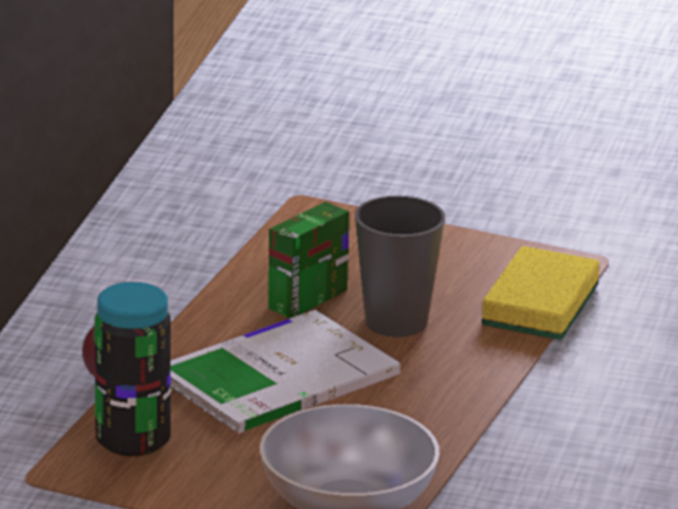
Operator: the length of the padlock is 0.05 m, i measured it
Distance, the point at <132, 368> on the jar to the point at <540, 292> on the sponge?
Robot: approximately 0.44 m
